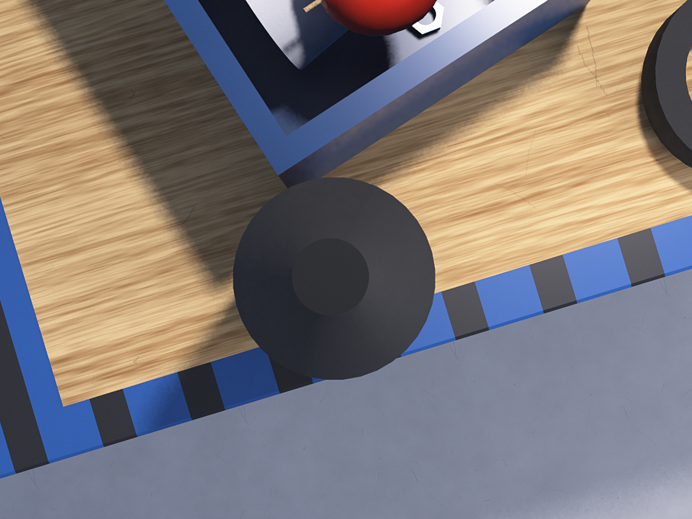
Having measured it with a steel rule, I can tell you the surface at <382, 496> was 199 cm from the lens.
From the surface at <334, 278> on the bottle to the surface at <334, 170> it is 35 cm.
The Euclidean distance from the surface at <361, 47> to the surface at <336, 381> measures 97 cm.
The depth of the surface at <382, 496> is 199 cm.
